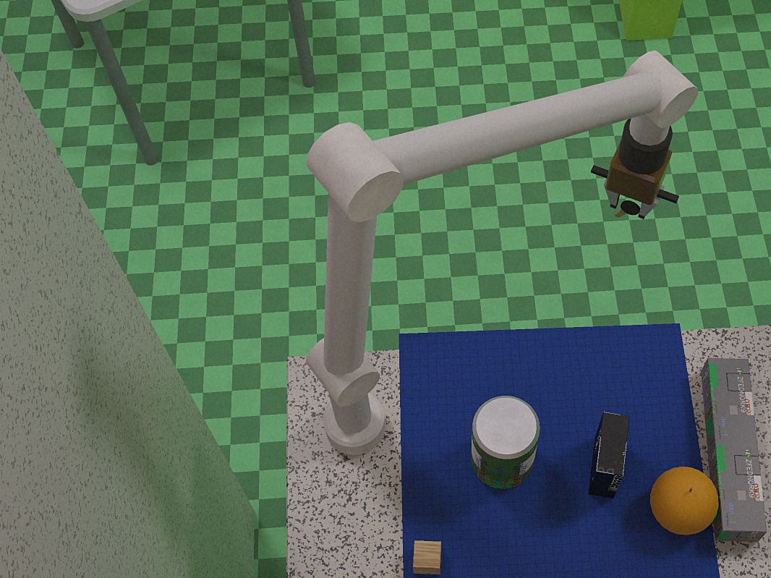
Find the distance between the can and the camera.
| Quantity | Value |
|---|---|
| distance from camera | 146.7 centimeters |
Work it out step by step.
Distance from the camera = 146.7 cm (your figure)
No estimate is needed, so the answer is 146.7 cm.
